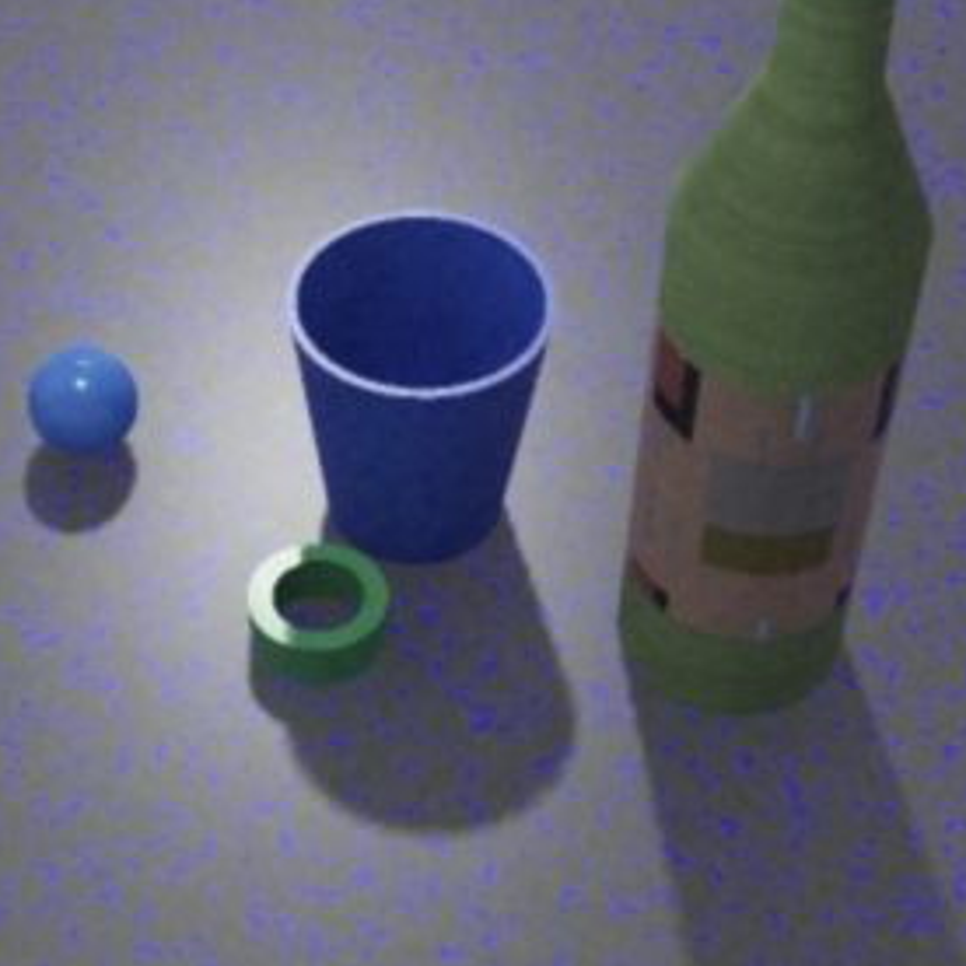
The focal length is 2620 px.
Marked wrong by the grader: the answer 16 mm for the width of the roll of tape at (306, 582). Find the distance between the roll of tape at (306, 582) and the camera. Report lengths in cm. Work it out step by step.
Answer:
Real size ≈ 4.6 cm
Edges: (250, 614), (386, 614)
Size in pixels = 386 − 250 = 136 px
Depth = focal length × real size ÷ size in pixels = 2620 × 4.6 ÷ 136 = 88.6 cm
